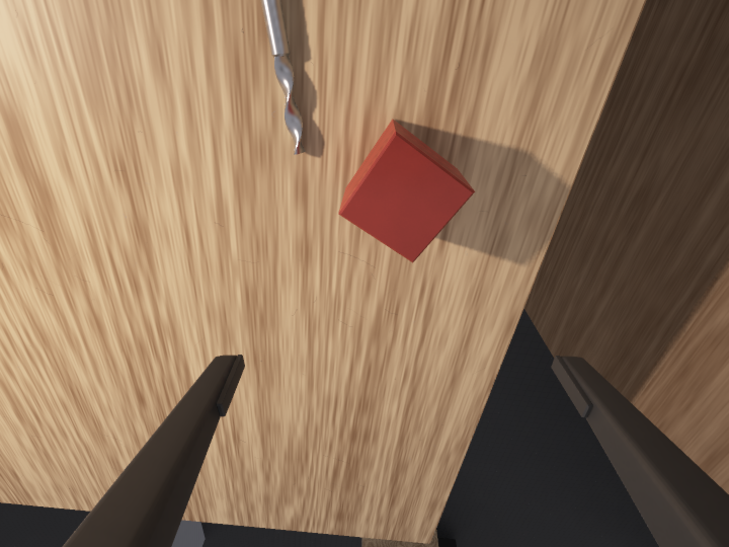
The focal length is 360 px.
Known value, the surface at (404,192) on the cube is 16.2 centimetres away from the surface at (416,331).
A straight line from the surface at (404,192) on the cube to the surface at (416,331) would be 16.2 centimetres long.
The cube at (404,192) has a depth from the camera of 20.9 centimetres.
